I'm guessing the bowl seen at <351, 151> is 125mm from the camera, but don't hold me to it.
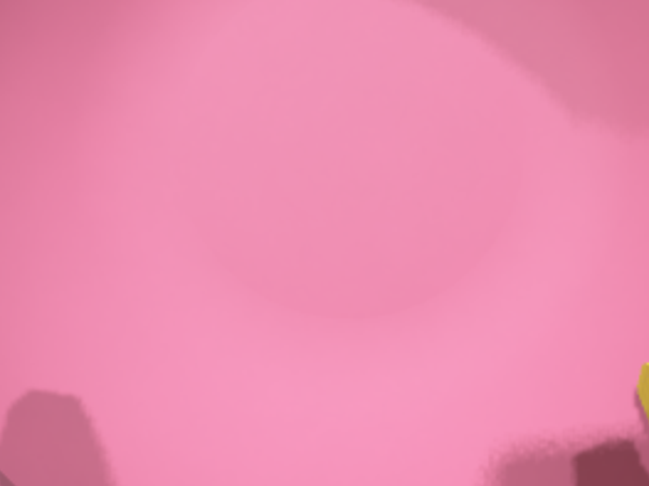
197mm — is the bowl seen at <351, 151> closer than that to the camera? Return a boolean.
true
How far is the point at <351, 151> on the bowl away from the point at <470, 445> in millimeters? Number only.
58
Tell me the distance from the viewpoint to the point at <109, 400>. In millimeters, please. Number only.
129
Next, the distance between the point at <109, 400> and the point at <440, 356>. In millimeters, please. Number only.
61
